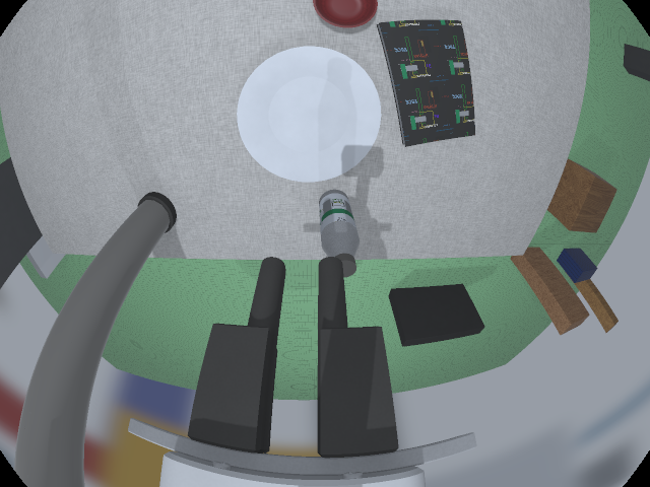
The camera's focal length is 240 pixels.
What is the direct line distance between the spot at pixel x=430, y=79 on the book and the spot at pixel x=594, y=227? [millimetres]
about 2335 mm
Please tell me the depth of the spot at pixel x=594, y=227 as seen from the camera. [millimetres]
about 1111 mm
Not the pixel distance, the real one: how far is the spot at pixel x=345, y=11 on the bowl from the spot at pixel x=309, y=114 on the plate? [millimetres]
about 172 mm
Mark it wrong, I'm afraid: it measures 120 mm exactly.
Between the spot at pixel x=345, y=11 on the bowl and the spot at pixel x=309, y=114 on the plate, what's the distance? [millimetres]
120 mm
